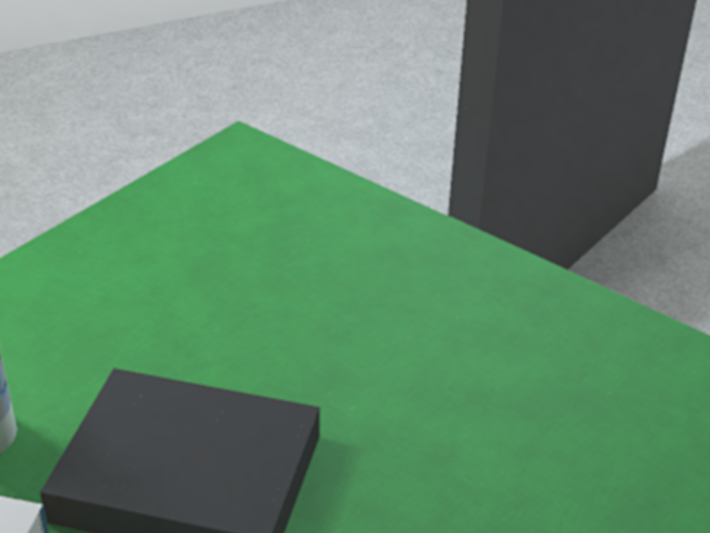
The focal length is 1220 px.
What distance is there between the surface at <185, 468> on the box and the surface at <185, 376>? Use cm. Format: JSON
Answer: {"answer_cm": 18.9}
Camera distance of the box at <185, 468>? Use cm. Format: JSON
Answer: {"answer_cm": 119.6}
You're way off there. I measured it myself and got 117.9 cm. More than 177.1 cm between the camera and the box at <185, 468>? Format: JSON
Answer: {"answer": false}
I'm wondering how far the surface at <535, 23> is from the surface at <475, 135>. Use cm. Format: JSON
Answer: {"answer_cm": 20.6}
